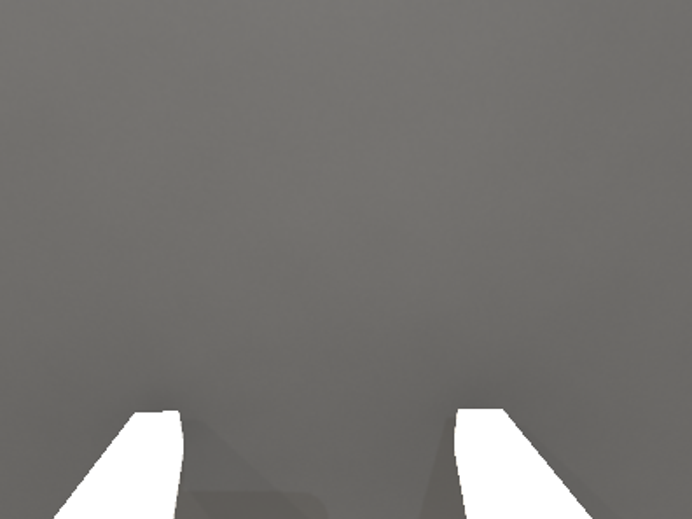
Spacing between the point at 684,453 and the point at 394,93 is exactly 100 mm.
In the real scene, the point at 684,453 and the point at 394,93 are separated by 100 mm, point to point.
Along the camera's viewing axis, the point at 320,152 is 104 mm out.
